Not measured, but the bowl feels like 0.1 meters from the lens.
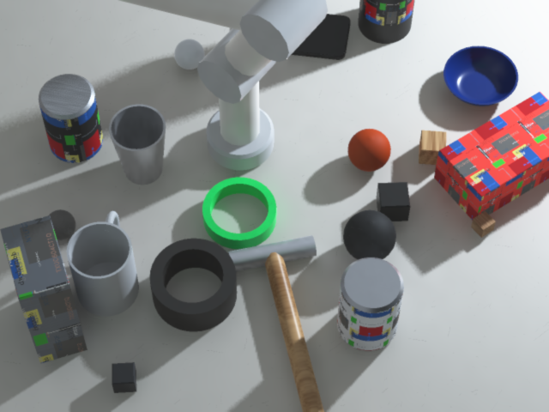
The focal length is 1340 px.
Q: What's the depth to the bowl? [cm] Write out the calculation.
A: Real span ≈ 9.9 cm
Edges: (443, 75), (517, 75)
Span in the image = 517 - 443 = 74 px
Distance = focal length · real span / span in the image = 1340 · 9.9 / 74 = 179.3 cm
